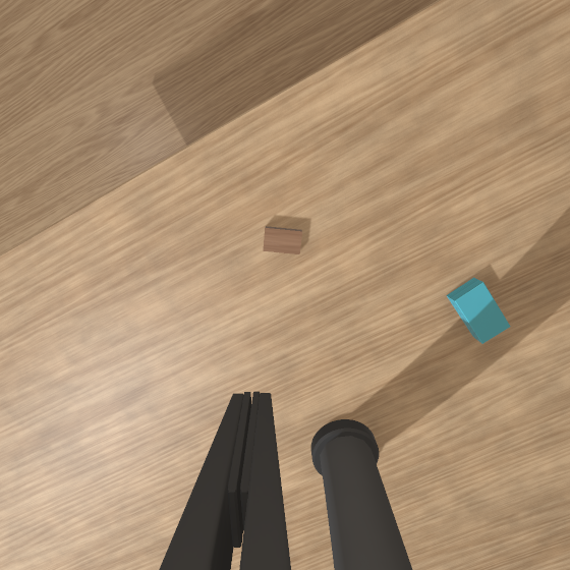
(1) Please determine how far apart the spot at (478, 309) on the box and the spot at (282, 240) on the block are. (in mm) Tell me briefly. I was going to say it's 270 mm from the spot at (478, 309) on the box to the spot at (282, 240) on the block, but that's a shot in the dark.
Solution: About 240 mm, straight-line.
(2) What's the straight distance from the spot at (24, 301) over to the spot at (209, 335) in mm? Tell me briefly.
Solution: Approximately 220 mm.
